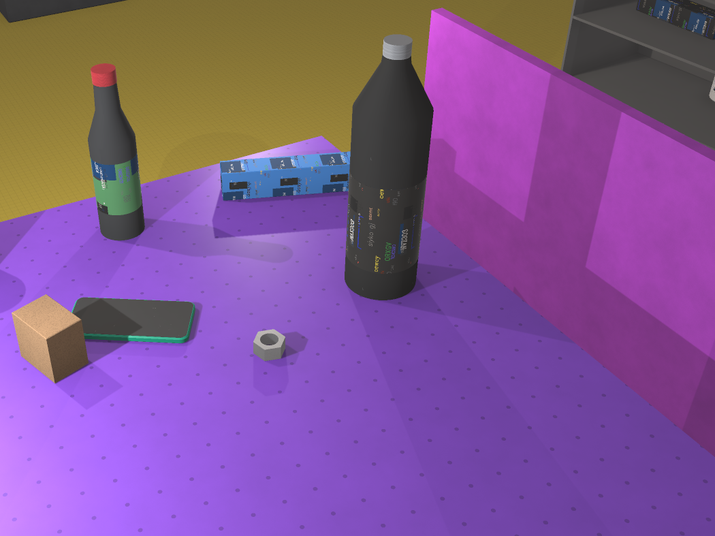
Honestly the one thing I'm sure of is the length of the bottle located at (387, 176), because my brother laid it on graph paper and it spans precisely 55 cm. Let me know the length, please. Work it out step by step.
Real size = 55.0 cm (from the question)
There's nothing to calculate: the length is 55.0 cm.
